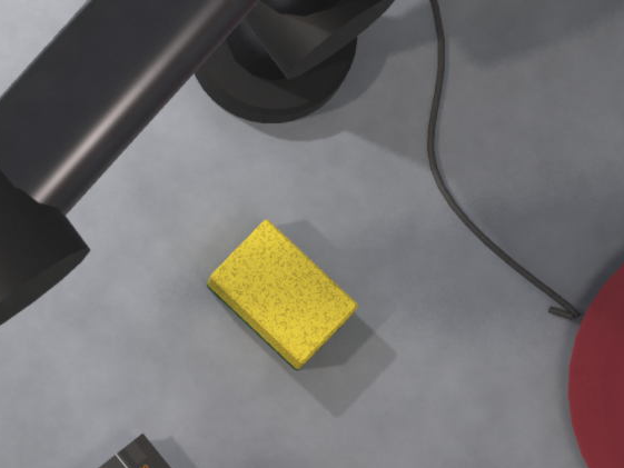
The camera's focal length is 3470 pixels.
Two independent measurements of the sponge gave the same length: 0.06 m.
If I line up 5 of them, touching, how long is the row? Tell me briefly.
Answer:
That would be 0.3 m.
